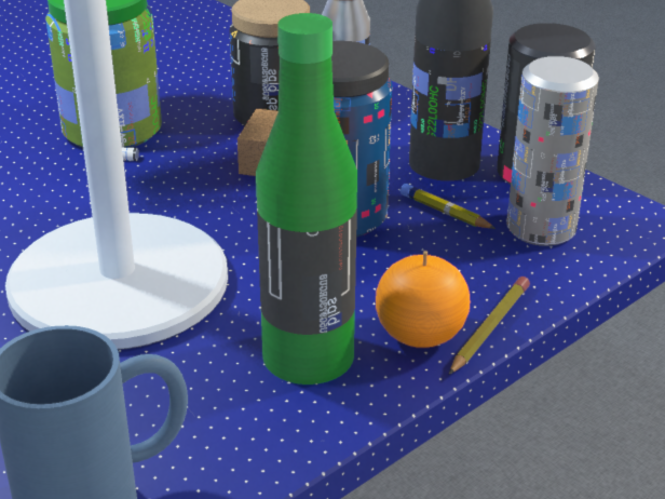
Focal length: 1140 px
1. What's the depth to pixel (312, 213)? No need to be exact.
Somewhere near 65 cm.
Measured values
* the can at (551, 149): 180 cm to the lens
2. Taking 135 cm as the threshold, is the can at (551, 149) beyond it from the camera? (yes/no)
yes
